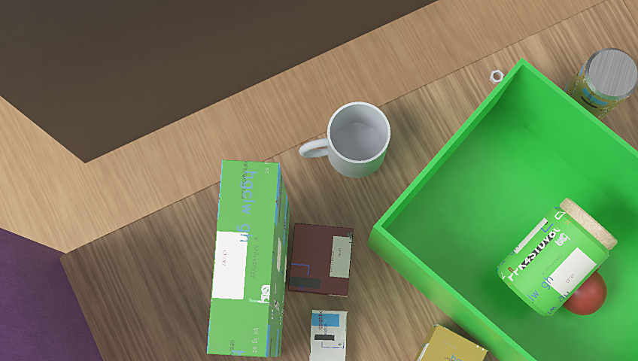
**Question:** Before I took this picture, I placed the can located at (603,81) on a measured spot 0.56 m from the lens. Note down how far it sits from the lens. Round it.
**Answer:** According to the information above, 0.56 m.

